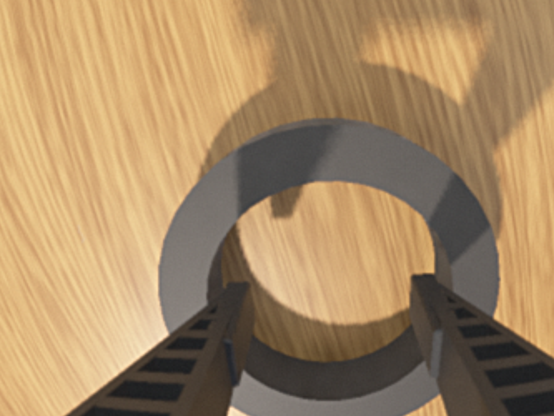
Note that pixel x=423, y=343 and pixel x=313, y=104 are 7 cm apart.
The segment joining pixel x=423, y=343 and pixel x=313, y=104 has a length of 7 cm.
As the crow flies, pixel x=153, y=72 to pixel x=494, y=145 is 10 cm.
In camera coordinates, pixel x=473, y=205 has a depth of 11 cm.
